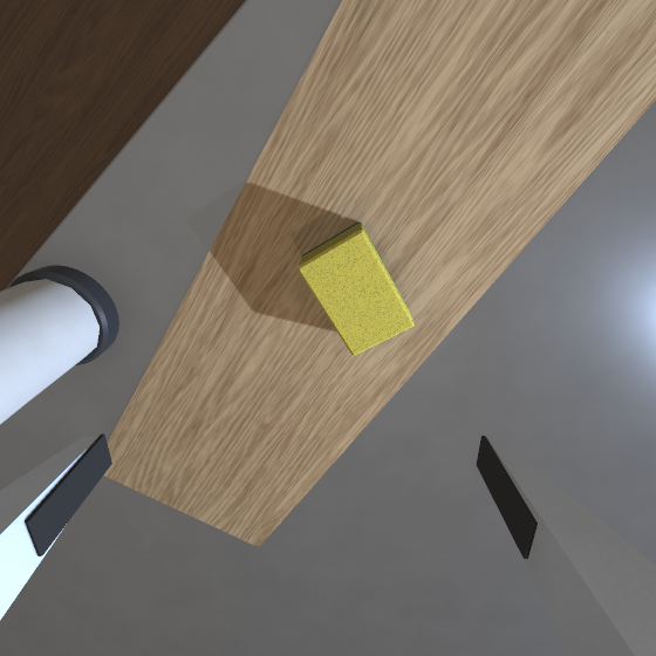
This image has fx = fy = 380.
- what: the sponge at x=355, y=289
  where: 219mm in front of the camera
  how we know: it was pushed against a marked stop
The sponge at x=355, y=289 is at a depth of 219mm.
